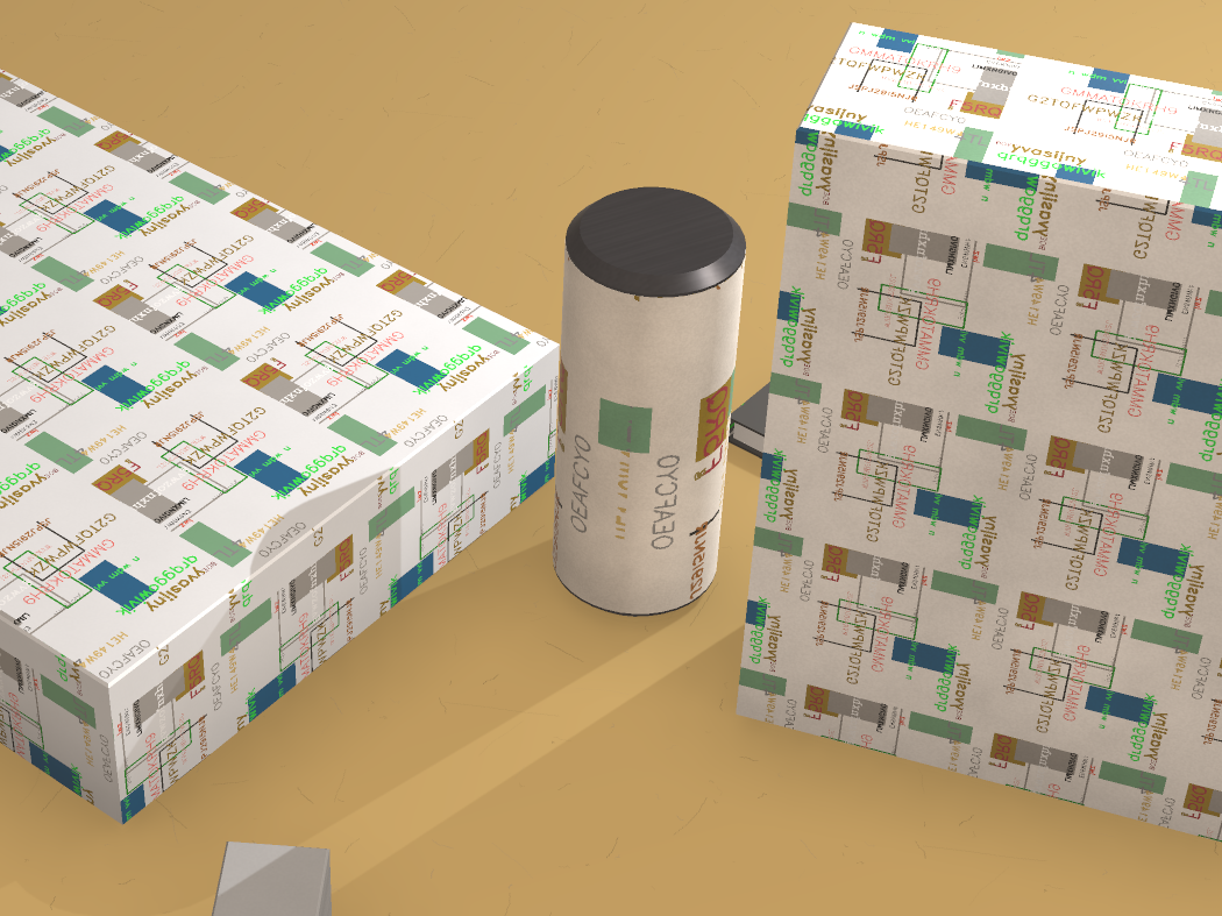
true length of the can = 14 cm
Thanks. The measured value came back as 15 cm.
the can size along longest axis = 15 cm
